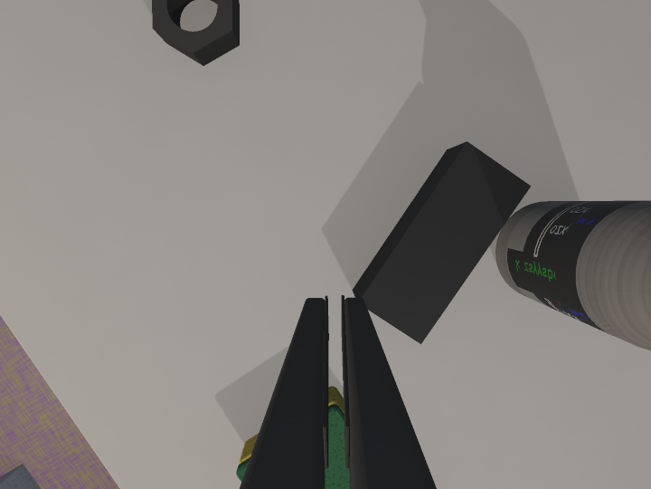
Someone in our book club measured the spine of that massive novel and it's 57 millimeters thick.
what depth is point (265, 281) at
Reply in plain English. I'd estimate 241 millimeters.
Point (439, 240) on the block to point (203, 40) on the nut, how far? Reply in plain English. They're about 151 millimeters apart.
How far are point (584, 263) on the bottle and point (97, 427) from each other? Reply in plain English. It comes to 265 millimeters.
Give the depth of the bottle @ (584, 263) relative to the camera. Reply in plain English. It's roughly 163 millimeters from the lens.
